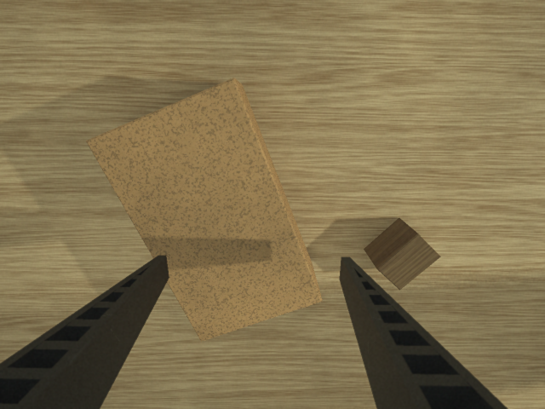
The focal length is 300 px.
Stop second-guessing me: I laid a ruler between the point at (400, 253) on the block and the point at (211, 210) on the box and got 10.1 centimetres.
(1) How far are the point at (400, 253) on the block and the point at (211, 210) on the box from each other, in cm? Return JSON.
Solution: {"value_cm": 10.1}
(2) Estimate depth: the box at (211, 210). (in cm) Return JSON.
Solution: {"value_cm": 13.3}
